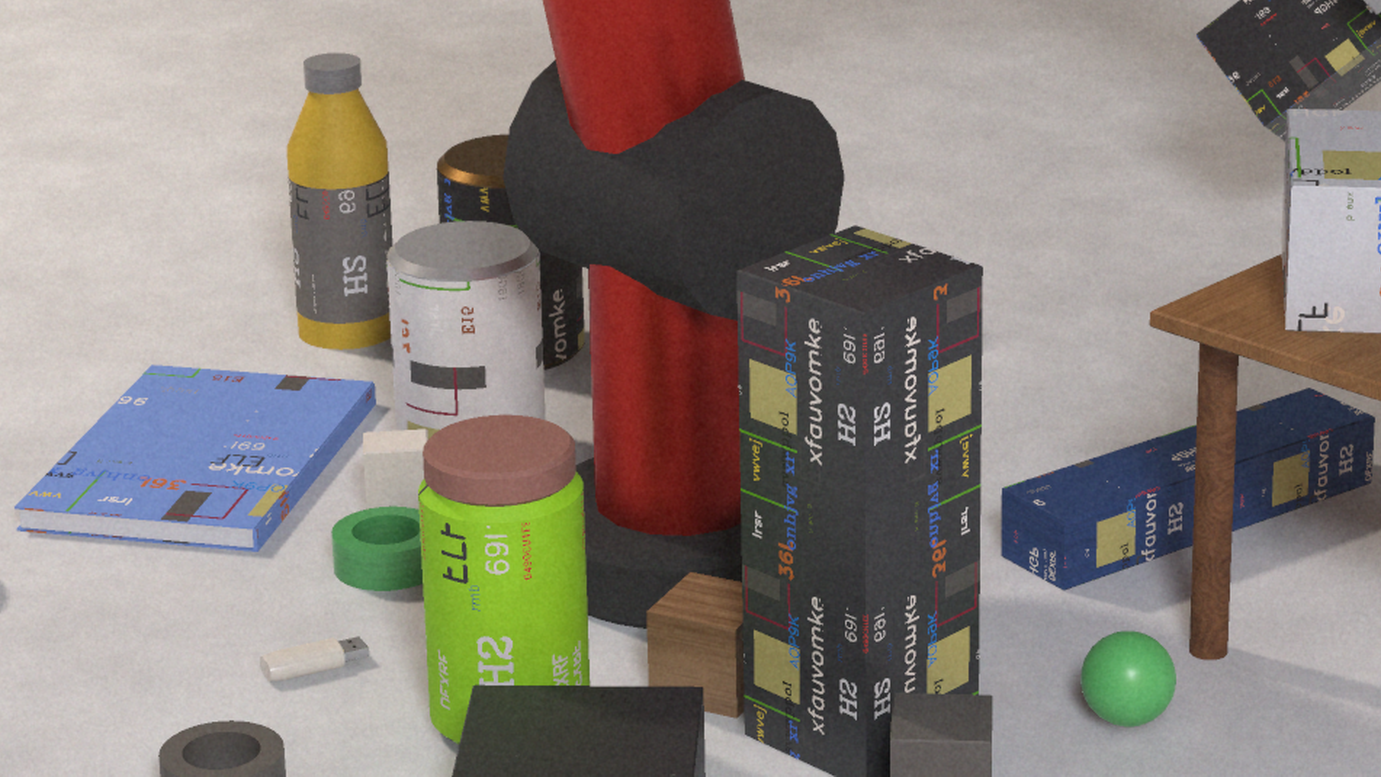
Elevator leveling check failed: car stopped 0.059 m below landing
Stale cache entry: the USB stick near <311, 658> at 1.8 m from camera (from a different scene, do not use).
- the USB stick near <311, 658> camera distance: 1.6 m.
